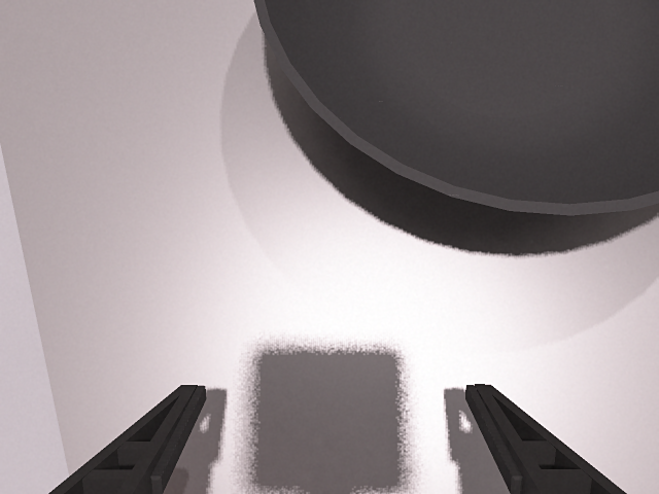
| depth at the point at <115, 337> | 17.8 cm |
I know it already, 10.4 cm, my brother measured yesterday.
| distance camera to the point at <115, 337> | 10.4 cm |
